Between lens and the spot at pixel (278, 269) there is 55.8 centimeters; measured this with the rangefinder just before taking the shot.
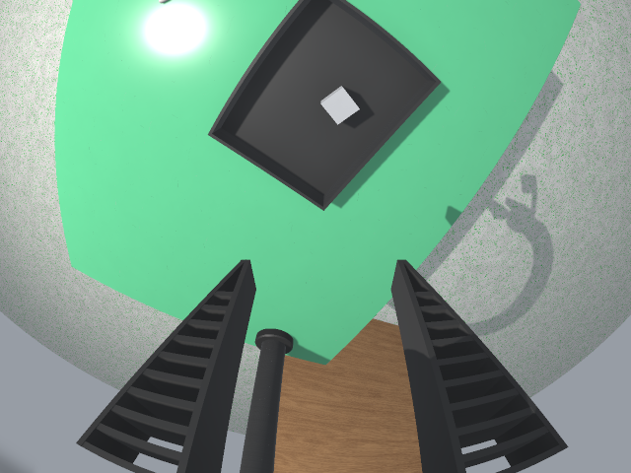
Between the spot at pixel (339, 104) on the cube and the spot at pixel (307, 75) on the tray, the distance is 7.1 centimeters.
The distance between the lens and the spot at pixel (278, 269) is 55.8 centimeters.
